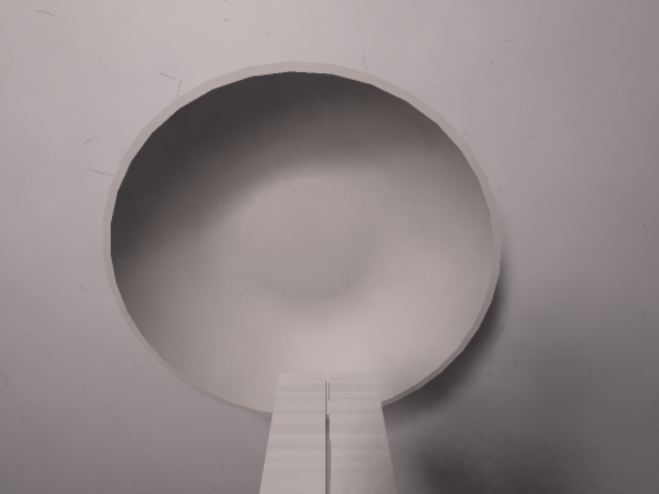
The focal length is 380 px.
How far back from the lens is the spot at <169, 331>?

approximately 17.8 centimeters

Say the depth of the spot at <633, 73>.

approximately 16.3 centimeters

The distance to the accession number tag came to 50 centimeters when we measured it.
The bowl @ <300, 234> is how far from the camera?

approximately 18.7 centimeters

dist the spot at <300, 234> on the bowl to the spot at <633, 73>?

approximately 16 centimeters

